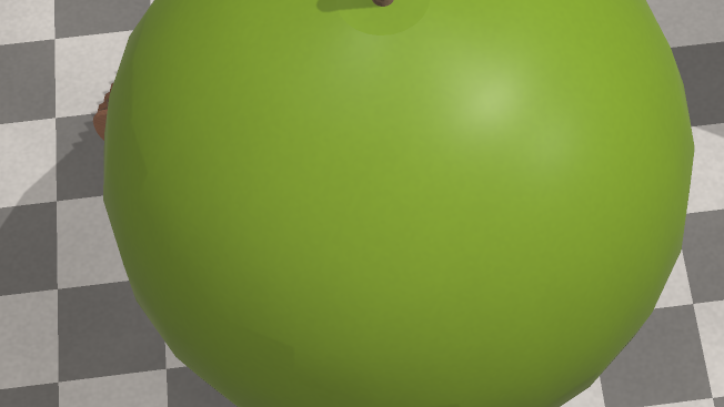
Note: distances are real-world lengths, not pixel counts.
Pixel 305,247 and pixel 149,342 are 0.066 m apart.
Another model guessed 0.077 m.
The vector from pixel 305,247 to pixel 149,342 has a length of 0.066 m.
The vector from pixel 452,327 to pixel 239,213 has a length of 0.026 m.
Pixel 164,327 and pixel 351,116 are 0.039 m apart.
